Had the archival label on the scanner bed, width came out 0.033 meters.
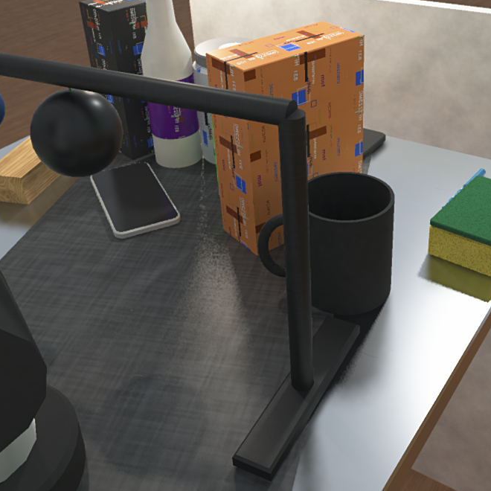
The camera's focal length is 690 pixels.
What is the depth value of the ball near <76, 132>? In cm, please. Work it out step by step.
Real size ≈ 6.5 cm
Opposite edges: (30, 125), (122, 141)
Size in the image = √((122 - 30)² + (141 - 125)²) = 93 px
Distance = focal length × real size / size in the image = 690 × 6.5 / 93 = 48.2 cm
